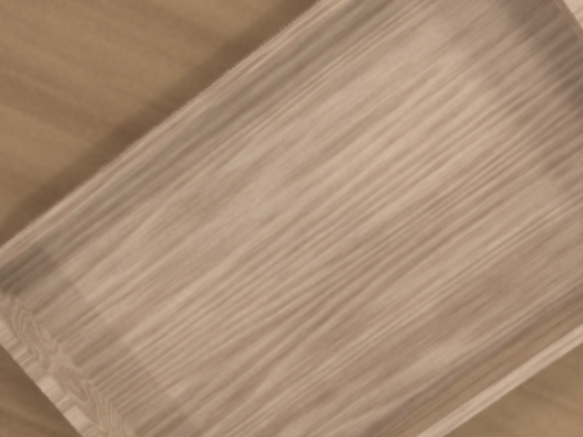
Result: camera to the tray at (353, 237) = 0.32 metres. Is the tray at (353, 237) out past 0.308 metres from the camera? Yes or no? Yes
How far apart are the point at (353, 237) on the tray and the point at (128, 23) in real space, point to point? Between the point at (353, 237) on the tray and the point at (128, 23), the distance is 0.087 metres.
